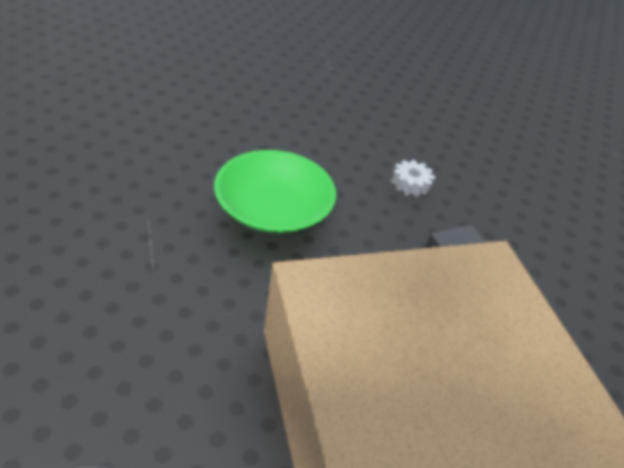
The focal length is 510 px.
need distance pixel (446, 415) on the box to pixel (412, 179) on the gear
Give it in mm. 276 mm
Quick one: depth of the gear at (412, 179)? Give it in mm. 486 mm
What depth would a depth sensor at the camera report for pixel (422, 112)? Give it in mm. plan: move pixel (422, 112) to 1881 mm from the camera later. 599 mm
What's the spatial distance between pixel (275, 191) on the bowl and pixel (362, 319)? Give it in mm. 206 mm
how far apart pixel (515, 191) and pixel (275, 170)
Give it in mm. 240 mm
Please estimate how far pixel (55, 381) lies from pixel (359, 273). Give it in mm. 201 mm
